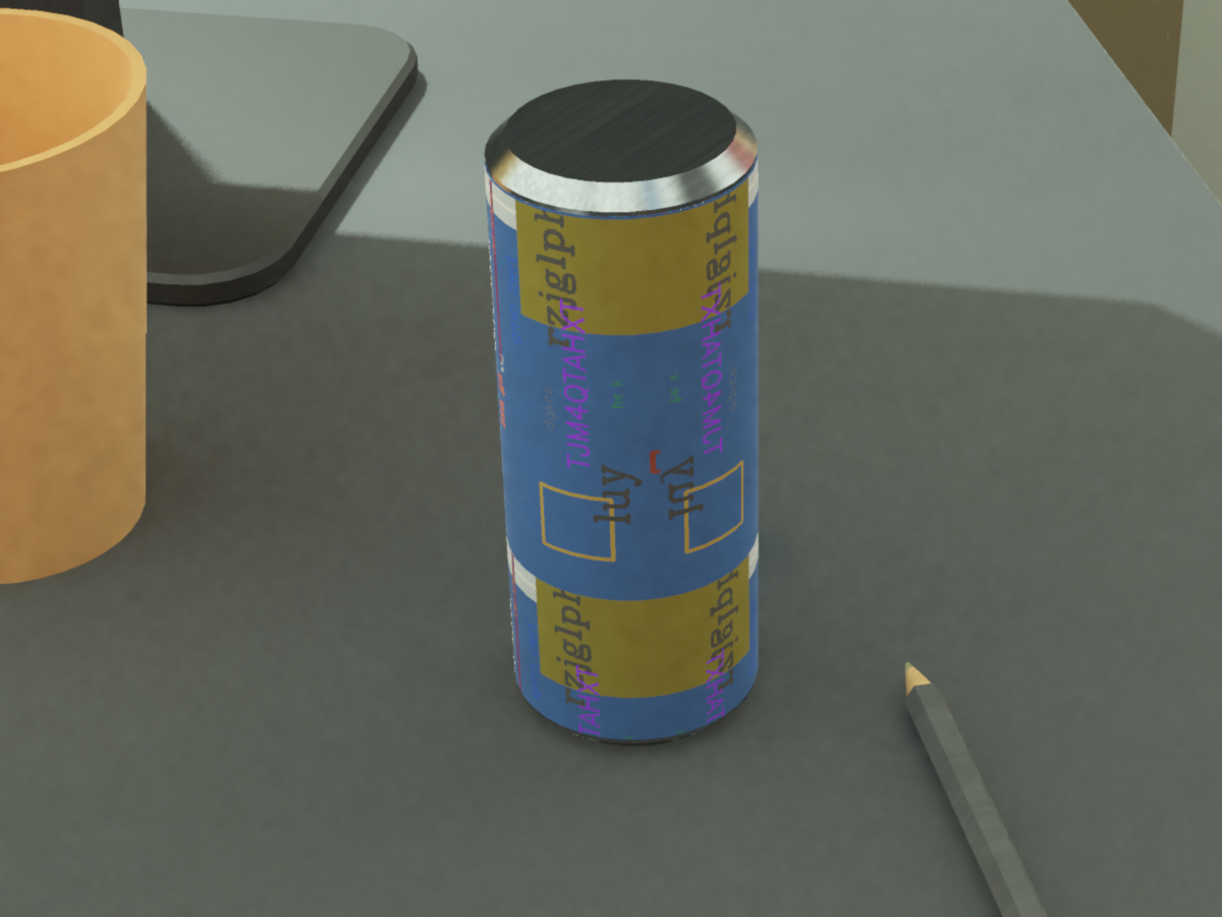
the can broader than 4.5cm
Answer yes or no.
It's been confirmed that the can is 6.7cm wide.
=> Yes.
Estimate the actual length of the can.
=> It's 18cm long.
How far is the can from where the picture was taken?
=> 69.2cm.
